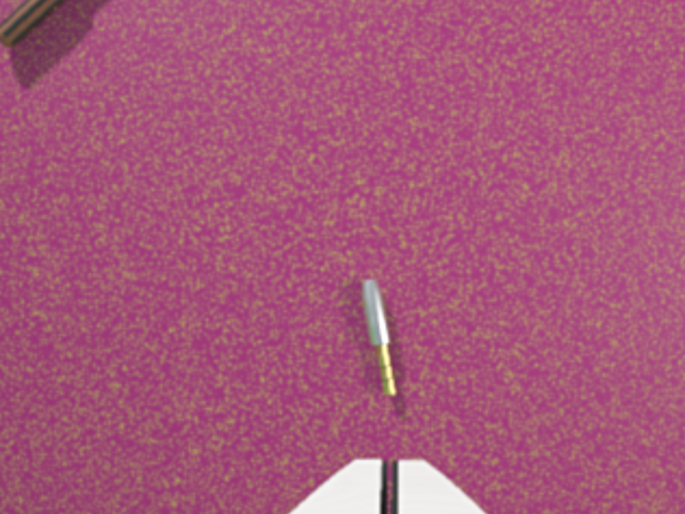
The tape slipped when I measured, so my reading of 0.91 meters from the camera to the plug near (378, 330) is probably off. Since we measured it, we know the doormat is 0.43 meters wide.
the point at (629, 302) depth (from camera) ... 0.341 meters
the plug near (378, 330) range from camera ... 0.333 meters
